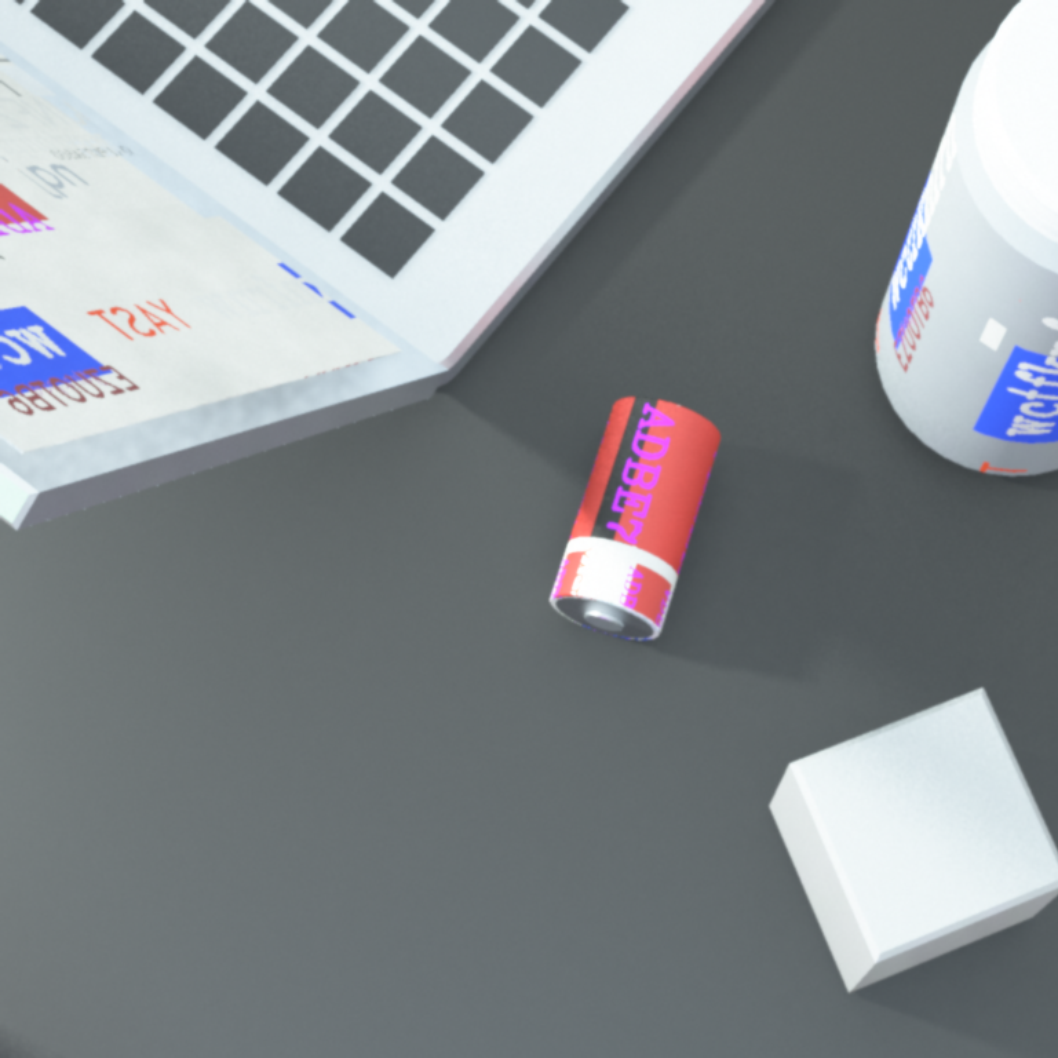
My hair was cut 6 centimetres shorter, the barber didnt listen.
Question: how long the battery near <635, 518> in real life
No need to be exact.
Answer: I'd say 5 centimetres.

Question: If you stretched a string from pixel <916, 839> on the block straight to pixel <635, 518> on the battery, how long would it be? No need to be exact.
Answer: I get 10 centimetres.

